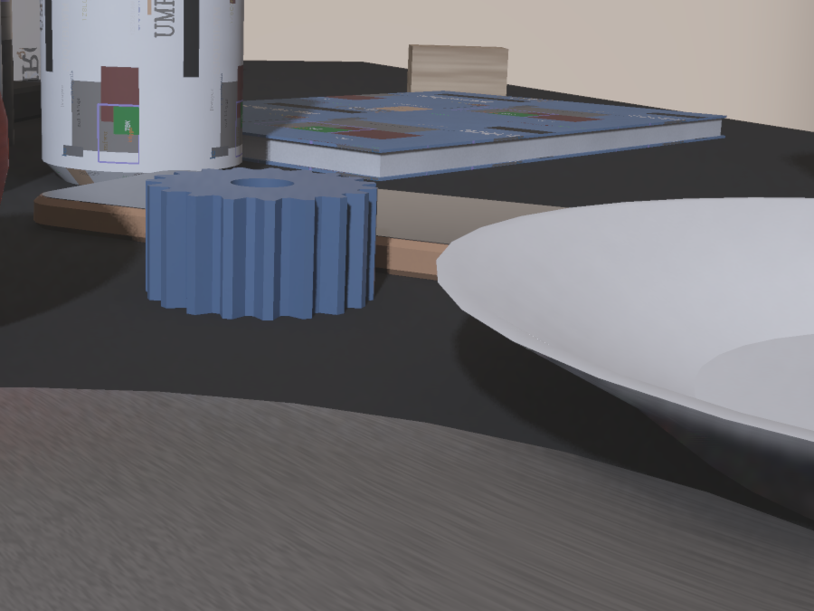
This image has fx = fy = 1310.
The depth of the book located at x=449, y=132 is 19.5 inches.
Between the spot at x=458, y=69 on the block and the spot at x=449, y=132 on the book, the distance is 10.3 inches.
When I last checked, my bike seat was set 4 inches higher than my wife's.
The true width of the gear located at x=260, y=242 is 1.8 inches.
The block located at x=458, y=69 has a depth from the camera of 29.5 inches.
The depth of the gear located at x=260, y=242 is 9.5 inches.
